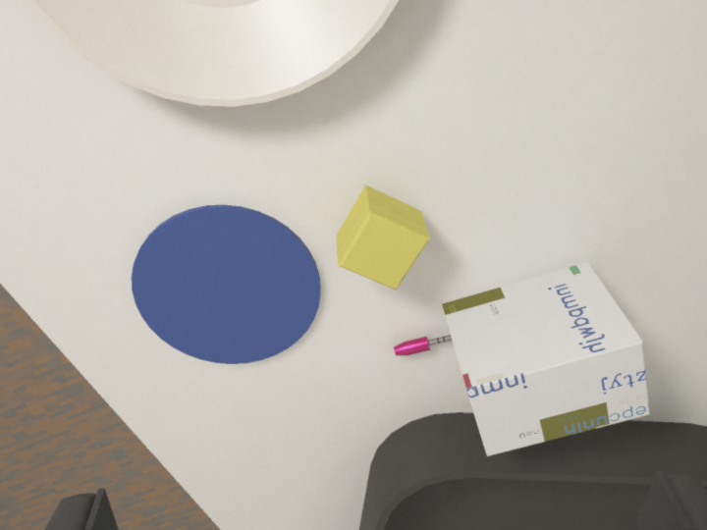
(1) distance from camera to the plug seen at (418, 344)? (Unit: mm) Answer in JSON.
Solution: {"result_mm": 377}
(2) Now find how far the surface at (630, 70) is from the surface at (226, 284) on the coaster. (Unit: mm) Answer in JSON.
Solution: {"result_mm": 232}
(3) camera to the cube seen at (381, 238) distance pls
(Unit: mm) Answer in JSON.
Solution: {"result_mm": 309}
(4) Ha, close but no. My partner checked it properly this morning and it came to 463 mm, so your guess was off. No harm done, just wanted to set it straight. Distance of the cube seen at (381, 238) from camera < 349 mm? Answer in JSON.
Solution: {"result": false}
